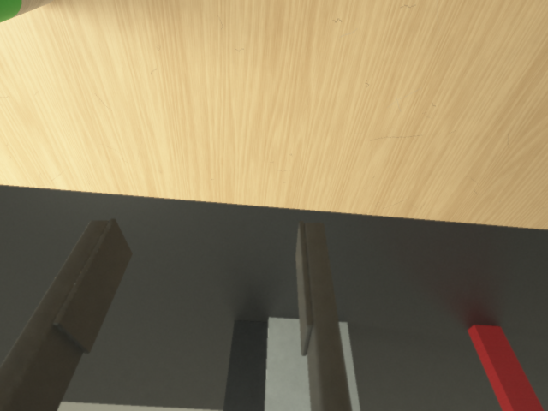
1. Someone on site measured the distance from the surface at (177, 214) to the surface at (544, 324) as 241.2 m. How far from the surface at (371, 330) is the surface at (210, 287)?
117.8 cm.
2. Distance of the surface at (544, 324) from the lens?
199.8 cm.
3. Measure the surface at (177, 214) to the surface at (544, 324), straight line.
That 241.2 m doesn't fit this picture. I'd estimate 241.2 cm.
